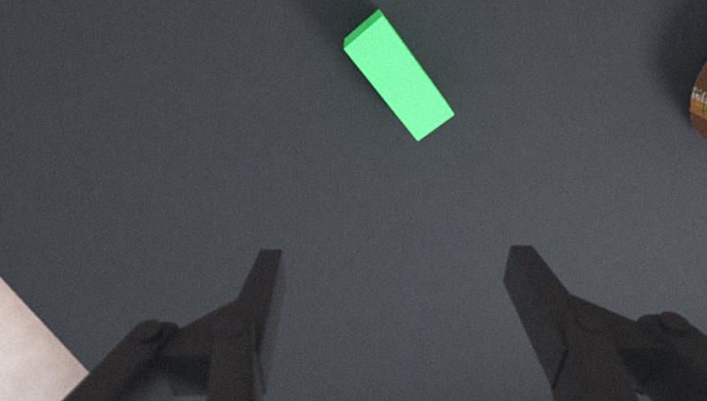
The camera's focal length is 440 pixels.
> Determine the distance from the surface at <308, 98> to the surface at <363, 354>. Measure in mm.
Approx. 242 mm.
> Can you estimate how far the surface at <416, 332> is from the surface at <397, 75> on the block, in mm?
Approx. 237 mm.
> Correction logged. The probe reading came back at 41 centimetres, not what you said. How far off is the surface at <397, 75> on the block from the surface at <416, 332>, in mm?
410 mm.
